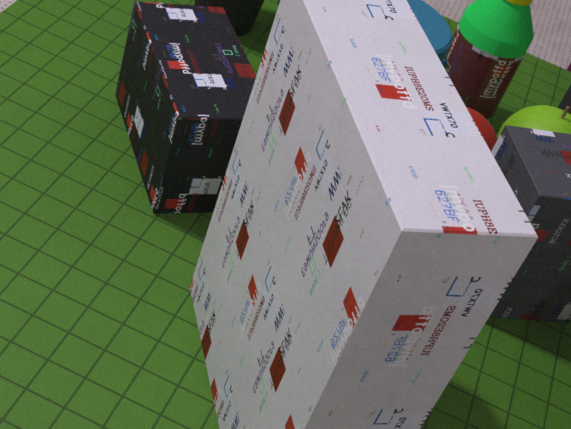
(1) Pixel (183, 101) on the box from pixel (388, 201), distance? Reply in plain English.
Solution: A string stretched from pixel (183, 101) on the box to pixel (388, 201) would measure 27.1 centimeters.
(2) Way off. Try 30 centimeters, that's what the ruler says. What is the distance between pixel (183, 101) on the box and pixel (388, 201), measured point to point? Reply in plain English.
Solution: The Euclidean distance from pixel (183, 101) on the box to pixel (388, 201) measures 30 centimeters.
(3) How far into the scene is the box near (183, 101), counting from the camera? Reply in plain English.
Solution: The box near (183, 101) sits 66.5 centimeters from the camera.
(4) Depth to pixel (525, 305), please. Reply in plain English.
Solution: The camera depth at pixel (525, 305) is 72.3 centimeters.
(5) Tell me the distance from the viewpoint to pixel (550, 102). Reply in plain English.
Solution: The z-distance from the camera to pixel (550, 102) is 98.1 centimeters.
